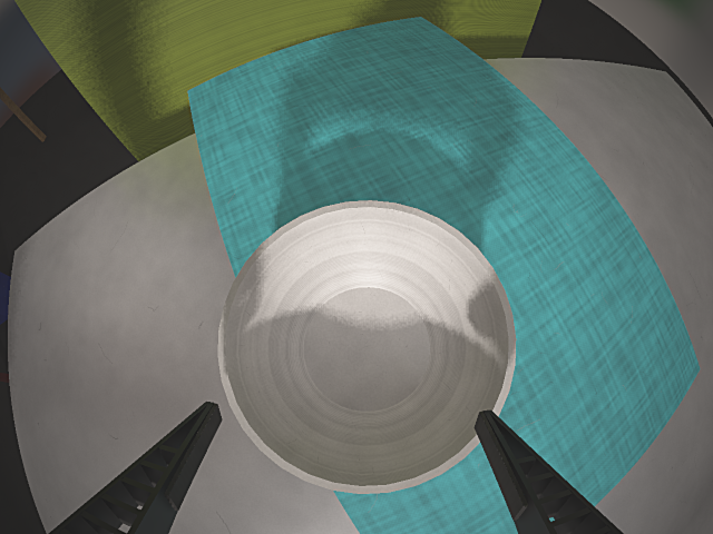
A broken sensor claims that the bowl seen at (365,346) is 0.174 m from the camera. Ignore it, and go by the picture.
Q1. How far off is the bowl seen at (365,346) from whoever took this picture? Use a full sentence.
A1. Seen from the camera, the bowl seen at (365,346) lies at a depth of 0.128 m.

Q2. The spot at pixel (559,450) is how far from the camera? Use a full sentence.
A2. The z-distance from the camera to the spot at pixel (559,450) is 0.108 m.

